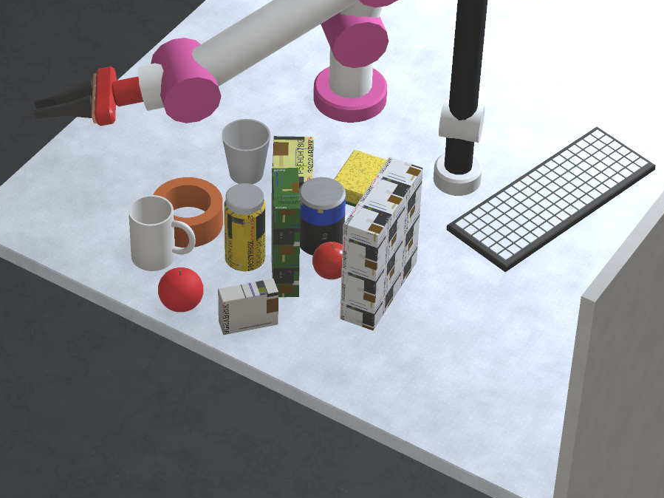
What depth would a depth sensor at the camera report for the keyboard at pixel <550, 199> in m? 3.66 meters.
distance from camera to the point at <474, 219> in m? 3.62 meters.
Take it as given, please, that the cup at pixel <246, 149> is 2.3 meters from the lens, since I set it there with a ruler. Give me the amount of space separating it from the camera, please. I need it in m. 2.3 meters.
